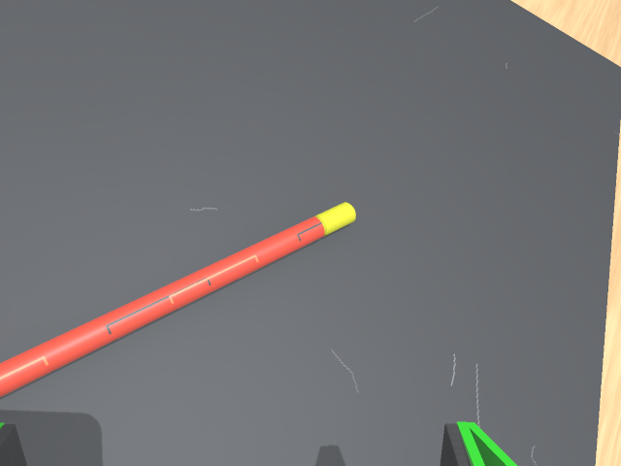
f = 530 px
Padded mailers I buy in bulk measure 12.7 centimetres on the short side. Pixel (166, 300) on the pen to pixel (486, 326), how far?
11.1 centimetres or so.
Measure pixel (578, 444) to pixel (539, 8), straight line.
About 21.7 centimetres.
